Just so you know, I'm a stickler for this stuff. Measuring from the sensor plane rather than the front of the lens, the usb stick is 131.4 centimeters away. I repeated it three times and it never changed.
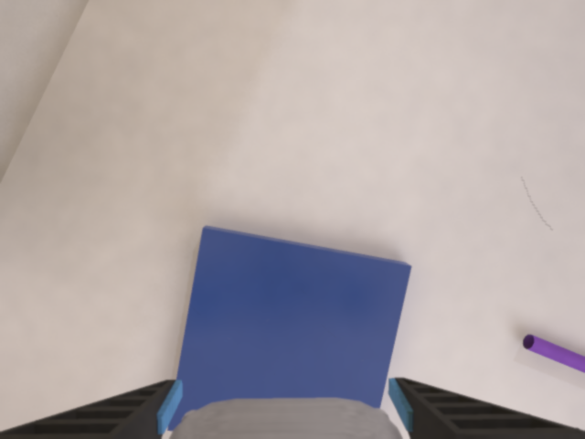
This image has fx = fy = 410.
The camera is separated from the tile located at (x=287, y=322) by 15.8 centimeters.
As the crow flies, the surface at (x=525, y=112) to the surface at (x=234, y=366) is 15.2 centimeters.
